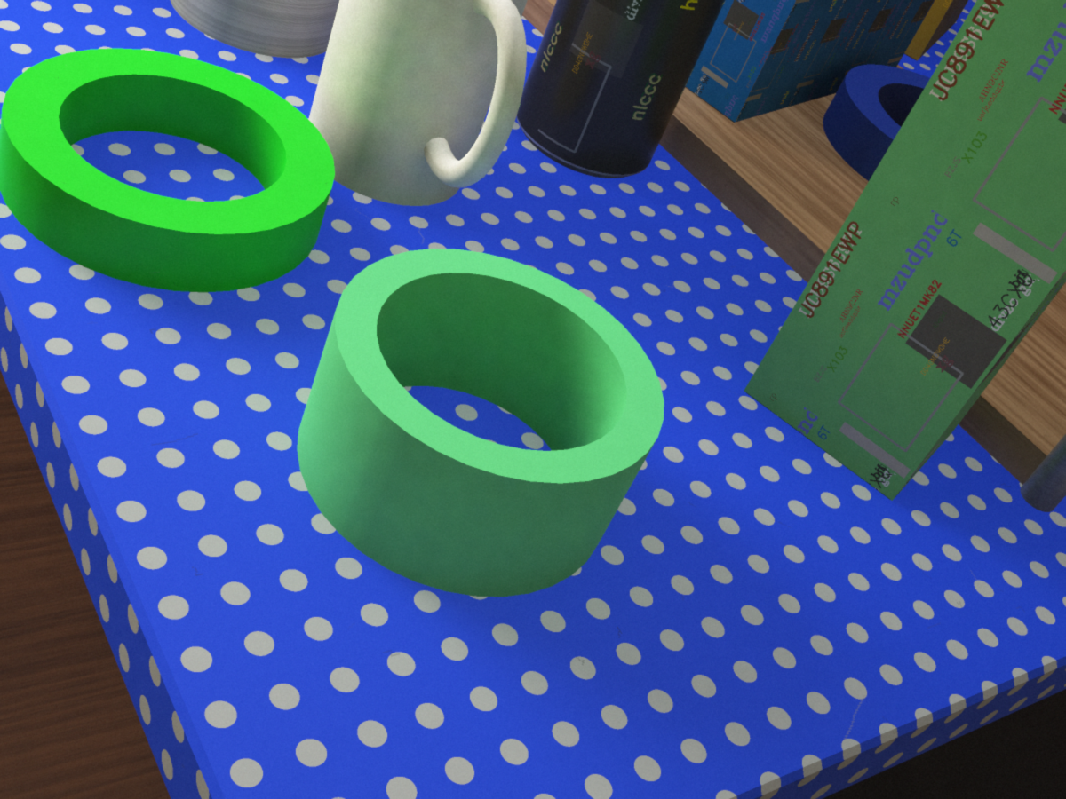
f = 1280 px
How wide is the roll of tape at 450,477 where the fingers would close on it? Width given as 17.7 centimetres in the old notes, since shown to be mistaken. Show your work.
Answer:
Depth ≈ 35.8 cm
Edges: (316, 371), (634, 478)
Apparent span = √((634 − 316)² + (478 − 371)²) = 336 px
Actual span = depth × apparent span / focal length = 35.8 × 336 / 1280 = 9.4 cm
